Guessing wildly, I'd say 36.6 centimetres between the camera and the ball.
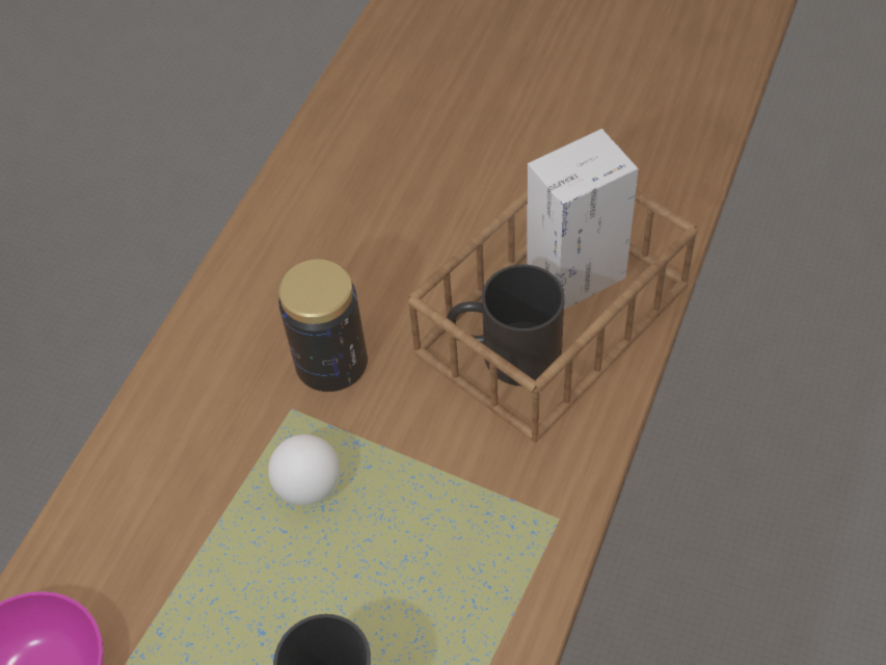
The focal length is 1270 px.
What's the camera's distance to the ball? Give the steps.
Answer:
Physical size ≈ 6.4 cm
Edges: (279, 495), (329, 445)
Size in pixels = √((329 − 279)² + (495 − 445)²) = 71 px
Depth = focal length × physical size / size in pixels = 1270 × 6.4 / 71 = 114.5 cm
